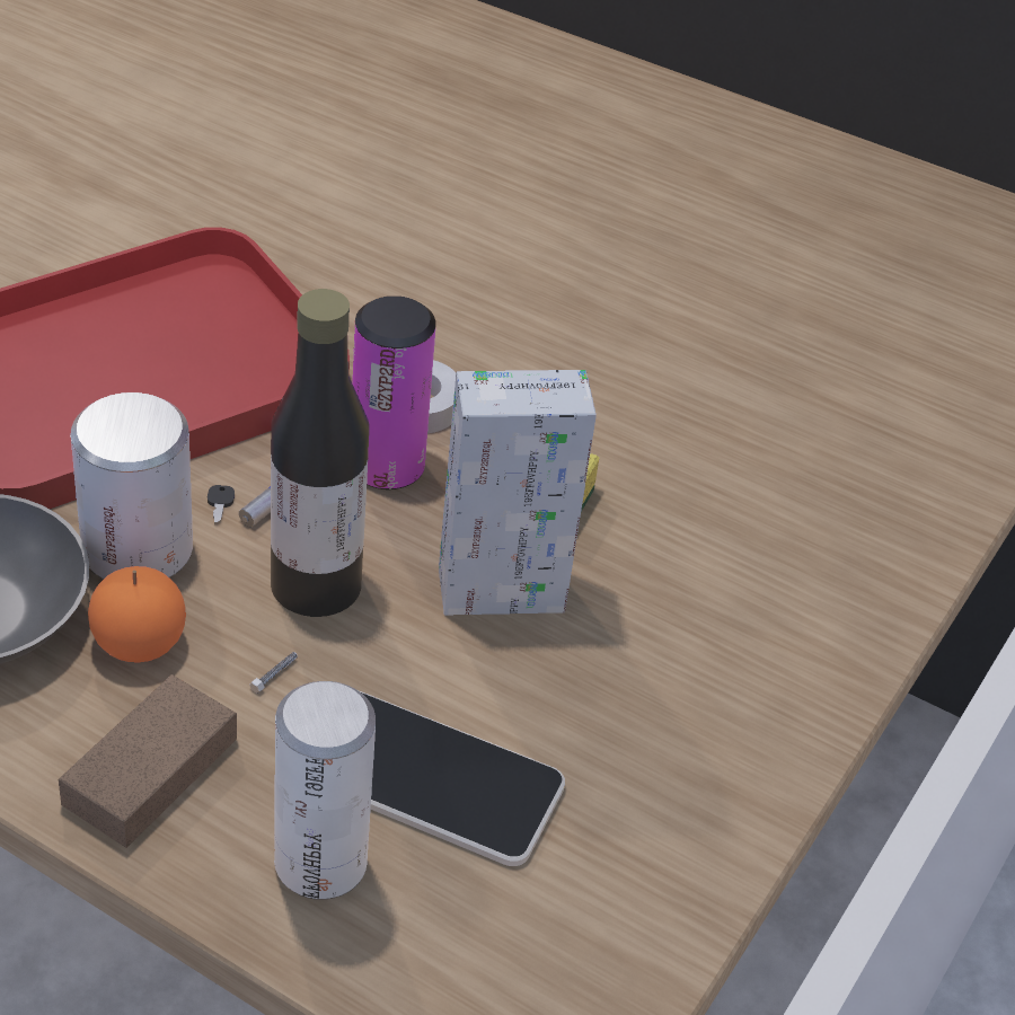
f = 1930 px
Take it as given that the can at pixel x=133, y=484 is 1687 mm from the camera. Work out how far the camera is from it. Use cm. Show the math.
Distance from the camera = 168.7 cm (given)
No estimate is needed, so the answer is 168.7 cm.
